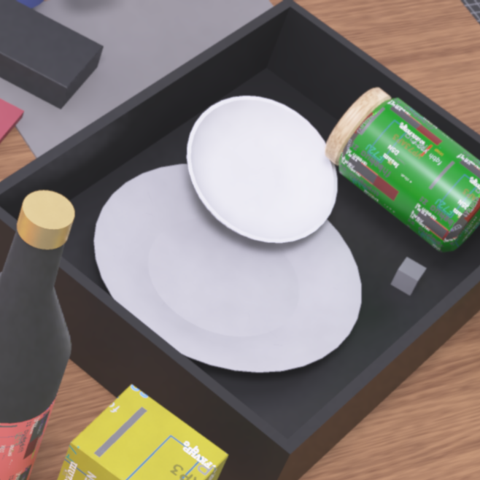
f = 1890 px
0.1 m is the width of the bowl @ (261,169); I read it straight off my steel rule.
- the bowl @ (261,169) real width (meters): 0.1
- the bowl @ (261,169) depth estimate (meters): 1.19
